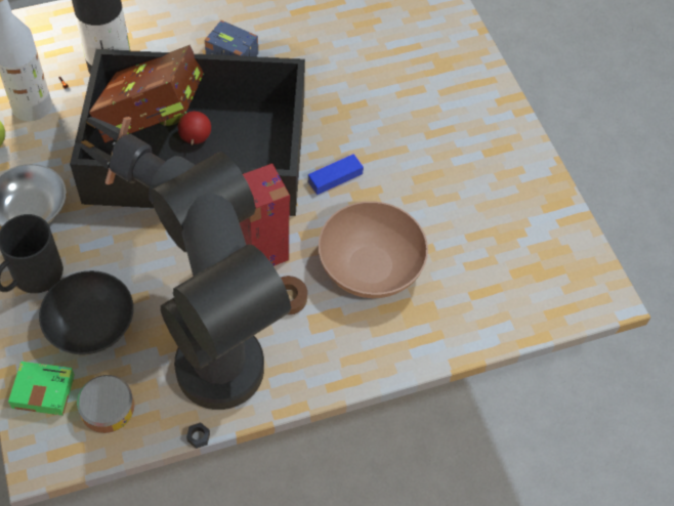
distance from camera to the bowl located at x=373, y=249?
Approximately 1.78 m.
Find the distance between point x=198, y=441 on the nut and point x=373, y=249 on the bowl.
Approximately 0.45 m.
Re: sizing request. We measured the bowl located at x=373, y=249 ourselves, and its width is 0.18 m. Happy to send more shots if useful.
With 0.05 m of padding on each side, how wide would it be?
0.28 m.
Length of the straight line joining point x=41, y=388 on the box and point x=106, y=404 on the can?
Approximately 0.11 m.
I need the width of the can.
Approximately 0.08 m.
